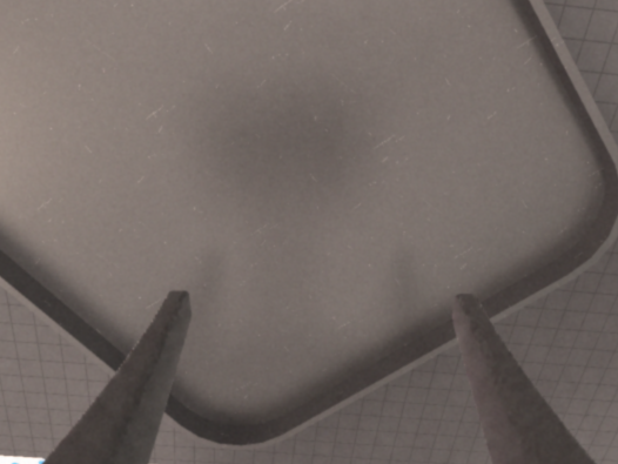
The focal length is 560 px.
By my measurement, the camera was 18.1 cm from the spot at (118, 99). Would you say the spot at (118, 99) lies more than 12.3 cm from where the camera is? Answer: yes
